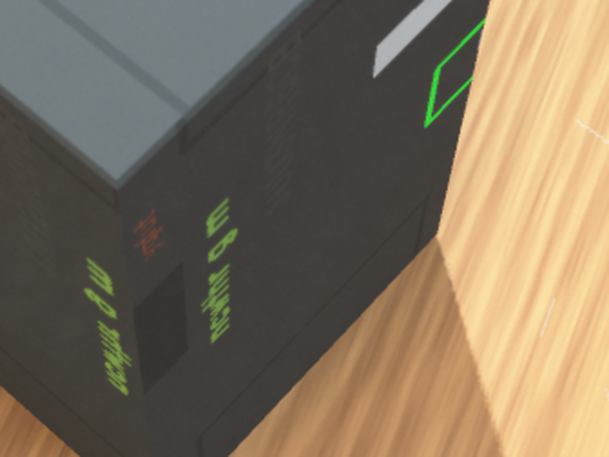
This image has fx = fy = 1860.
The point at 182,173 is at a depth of 26.6cm.
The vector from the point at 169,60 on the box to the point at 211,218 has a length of 3.9cm.
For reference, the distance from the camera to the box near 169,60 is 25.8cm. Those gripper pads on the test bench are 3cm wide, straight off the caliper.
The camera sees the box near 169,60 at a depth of 25.8cm.
